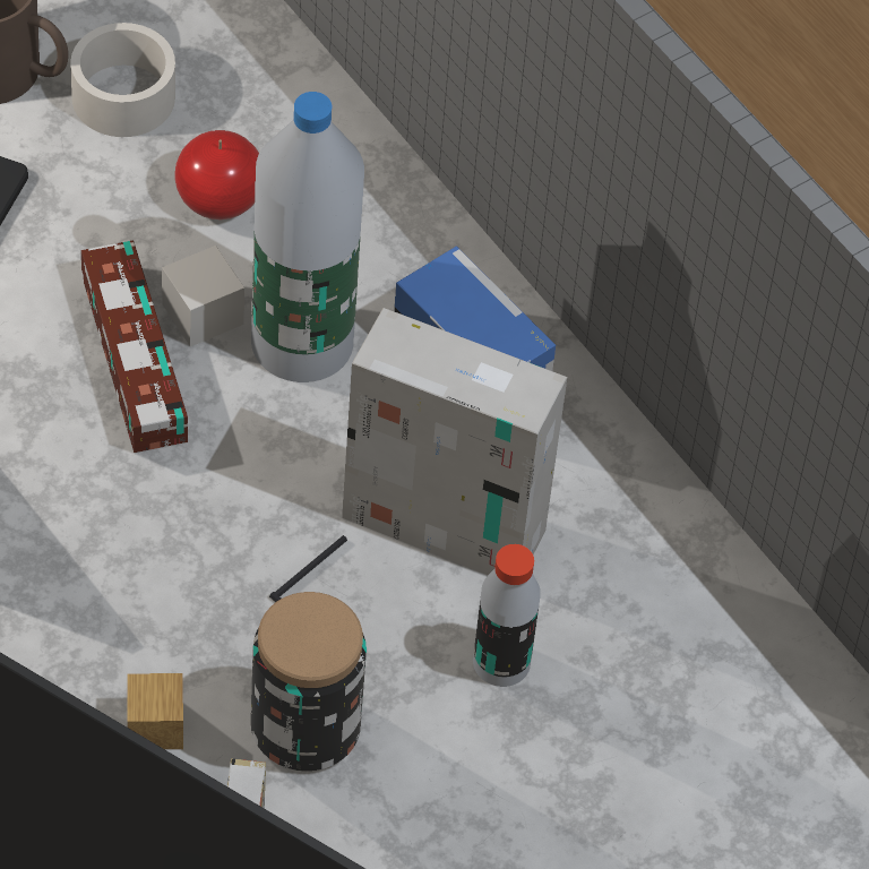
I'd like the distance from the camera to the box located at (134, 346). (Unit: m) 3.23
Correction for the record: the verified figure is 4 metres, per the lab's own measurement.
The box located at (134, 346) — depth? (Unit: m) 4
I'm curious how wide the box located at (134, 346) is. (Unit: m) 0.06
